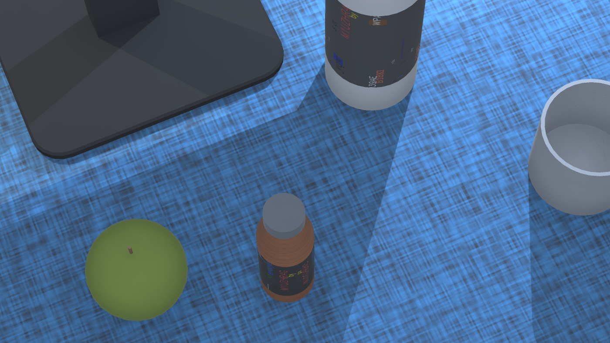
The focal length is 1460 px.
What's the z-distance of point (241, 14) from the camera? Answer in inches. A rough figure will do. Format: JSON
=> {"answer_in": 48}
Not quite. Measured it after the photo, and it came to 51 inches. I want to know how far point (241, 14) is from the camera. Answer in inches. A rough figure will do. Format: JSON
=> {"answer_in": 51}
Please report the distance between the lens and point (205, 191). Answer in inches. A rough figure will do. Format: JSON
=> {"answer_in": 49}
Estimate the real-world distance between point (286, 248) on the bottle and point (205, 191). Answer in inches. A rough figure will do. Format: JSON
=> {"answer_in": 6}
